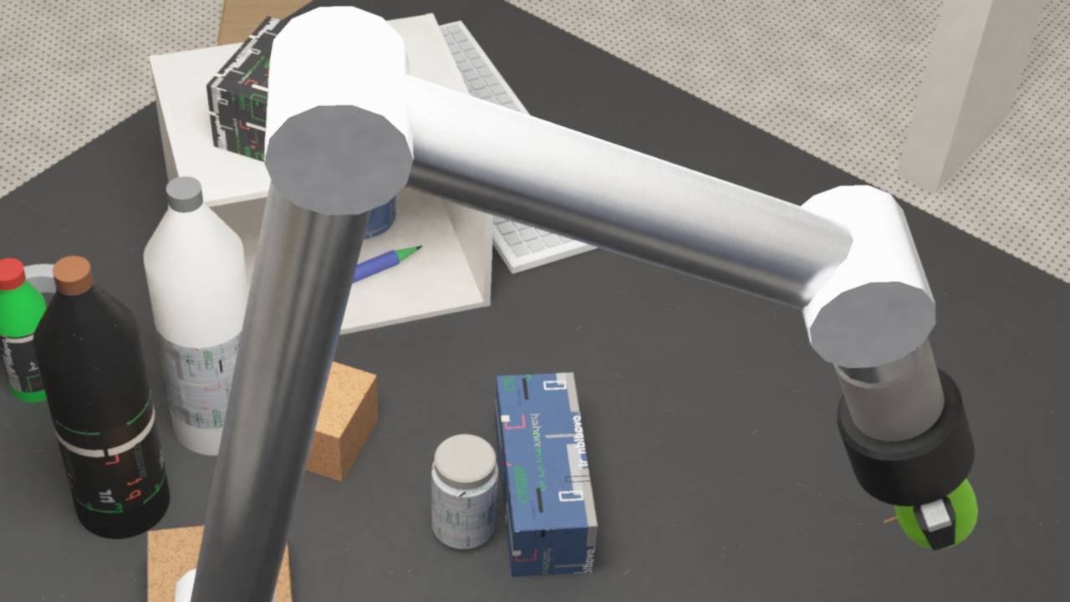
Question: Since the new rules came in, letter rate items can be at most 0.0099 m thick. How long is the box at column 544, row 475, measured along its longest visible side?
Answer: around 0.2 m

